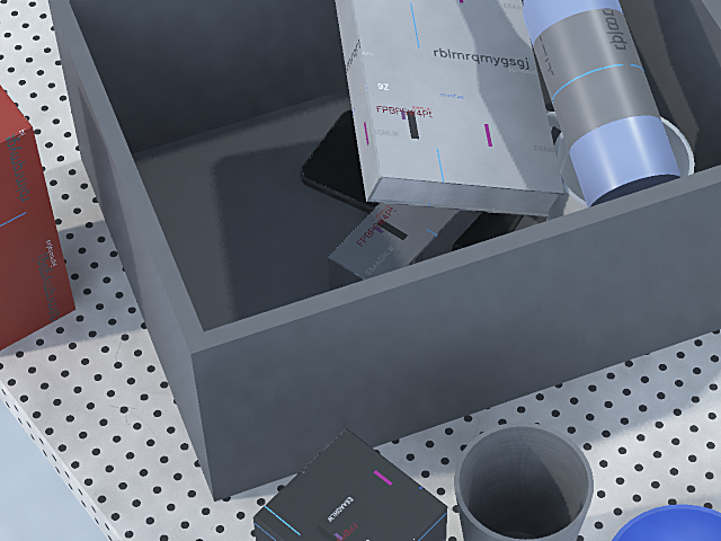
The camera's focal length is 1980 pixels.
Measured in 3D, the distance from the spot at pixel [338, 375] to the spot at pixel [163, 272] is 126 millimetres.
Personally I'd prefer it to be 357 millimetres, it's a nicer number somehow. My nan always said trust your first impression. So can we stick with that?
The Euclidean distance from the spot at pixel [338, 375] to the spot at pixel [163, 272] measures 126 millimetres.
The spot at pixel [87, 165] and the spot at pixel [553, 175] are 339 millimetres apart.
